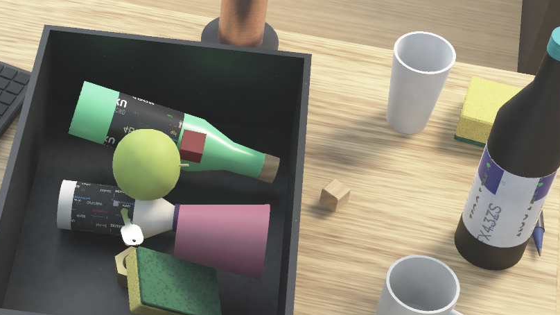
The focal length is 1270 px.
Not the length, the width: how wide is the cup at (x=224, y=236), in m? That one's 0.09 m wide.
0.09 m.
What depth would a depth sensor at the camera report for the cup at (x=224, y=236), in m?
1.26 m.
